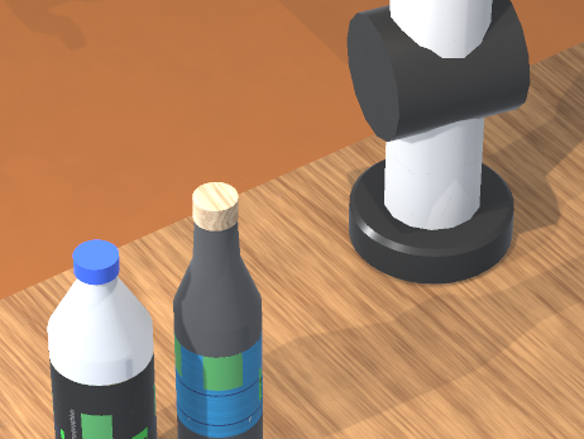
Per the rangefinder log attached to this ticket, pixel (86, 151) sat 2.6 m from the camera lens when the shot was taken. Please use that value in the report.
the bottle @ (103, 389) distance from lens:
1.49 m
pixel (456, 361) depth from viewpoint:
1.65 m
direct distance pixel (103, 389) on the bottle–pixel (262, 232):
0.27 m
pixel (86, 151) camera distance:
2.6 m
